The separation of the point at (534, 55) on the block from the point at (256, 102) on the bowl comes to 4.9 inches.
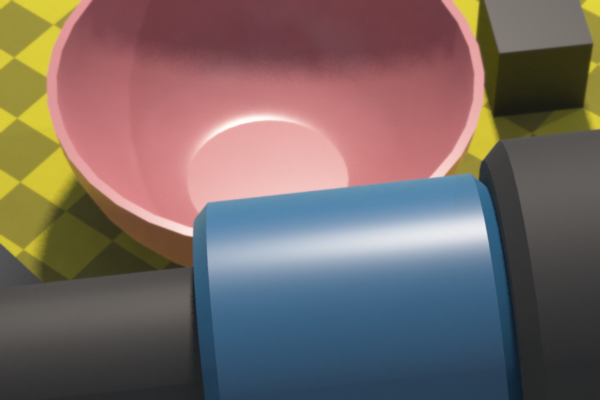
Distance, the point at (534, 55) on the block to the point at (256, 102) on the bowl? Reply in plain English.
According to the information above, 4.9 inches.
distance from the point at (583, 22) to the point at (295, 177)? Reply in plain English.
5.6 inches
